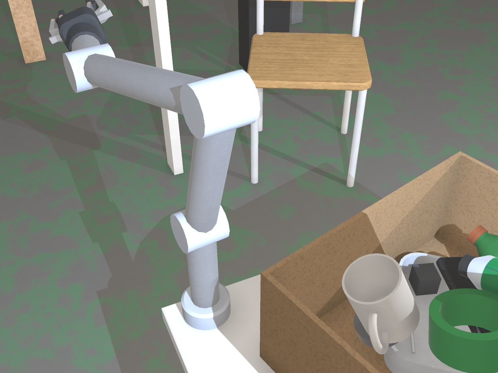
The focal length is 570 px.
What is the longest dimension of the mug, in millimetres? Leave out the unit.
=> 116
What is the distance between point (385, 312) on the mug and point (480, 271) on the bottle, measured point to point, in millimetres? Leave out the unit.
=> 138
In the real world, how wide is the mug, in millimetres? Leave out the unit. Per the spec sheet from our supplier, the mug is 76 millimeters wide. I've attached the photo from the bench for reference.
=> 76
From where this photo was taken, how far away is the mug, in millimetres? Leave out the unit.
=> 717
